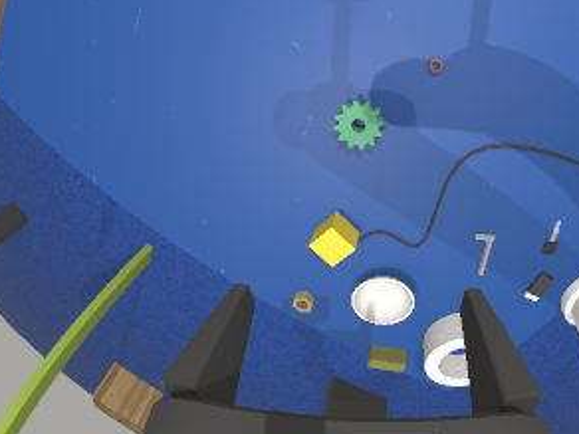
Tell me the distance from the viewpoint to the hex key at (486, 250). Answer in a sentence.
It's roughly 355 mm from the lens.
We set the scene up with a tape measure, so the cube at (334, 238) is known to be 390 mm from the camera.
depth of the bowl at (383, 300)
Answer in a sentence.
The depth is 459 mm.
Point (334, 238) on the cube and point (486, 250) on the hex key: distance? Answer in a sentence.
It comes to 193 mm.
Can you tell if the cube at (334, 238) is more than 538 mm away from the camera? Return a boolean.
False
